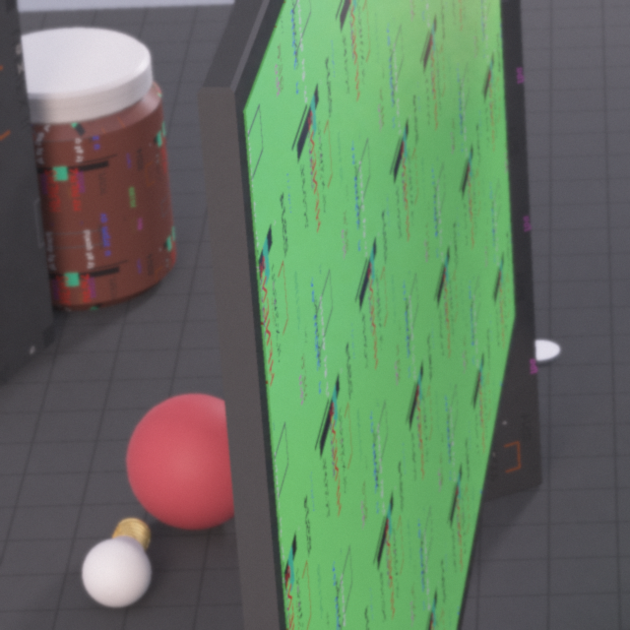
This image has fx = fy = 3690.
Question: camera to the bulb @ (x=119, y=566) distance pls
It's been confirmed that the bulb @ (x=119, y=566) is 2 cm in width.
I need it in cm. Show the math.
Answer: Physical size ≈ 2.0 cm (your figure)
Opposite edges: (84, 563), (149, 563)
Size in pixels = 149 - 84 = 65 px
Distance = focal length * physical size / size in pixels = 3690 * 2.0 / 65 = 113.5 cm
